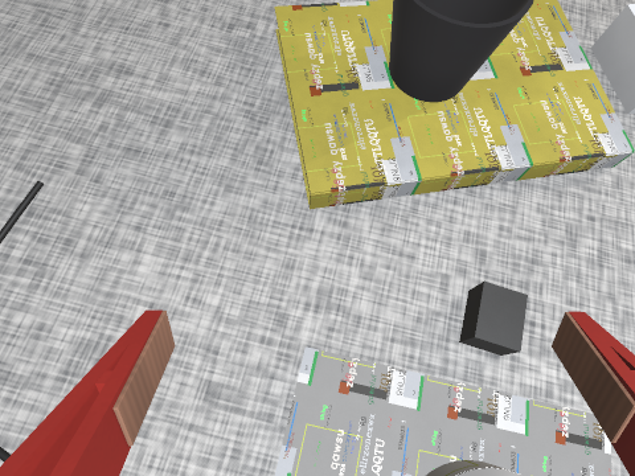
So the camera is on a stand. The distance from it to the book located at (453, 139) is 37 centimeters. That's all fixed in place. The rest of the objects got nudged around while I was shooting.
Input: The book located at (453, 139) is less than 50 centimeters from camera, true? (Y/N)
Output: Y
